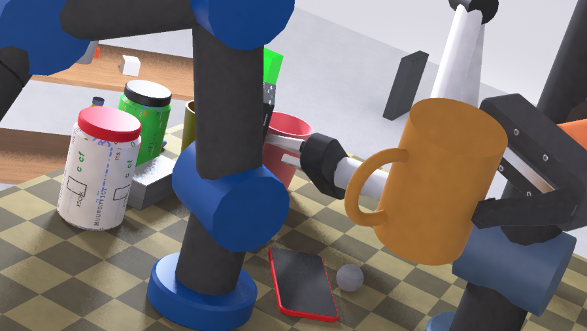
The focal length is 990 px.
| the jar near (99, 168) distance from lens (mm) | 1228 |
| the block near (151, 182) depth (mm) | 1349 |
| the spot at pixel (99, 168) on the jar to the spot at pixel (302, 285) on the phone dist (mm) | 293 |
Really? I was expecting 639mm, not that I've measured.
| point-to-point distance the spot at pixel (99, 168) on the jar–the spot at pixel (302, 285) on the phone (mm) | 293 |
